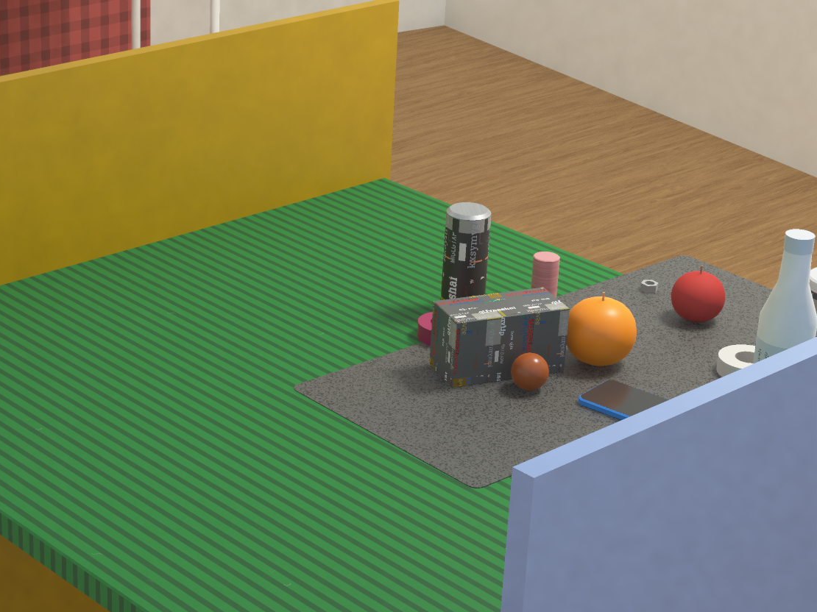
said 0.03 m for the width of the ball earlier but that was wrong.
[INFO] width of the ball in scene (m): 0.04
